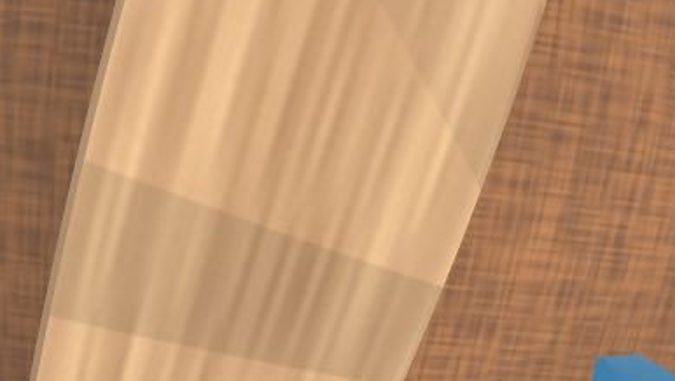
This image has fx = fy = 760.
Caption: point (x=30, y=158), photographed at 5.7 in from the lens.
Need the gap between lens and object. Based on your figure, 5.7 in.
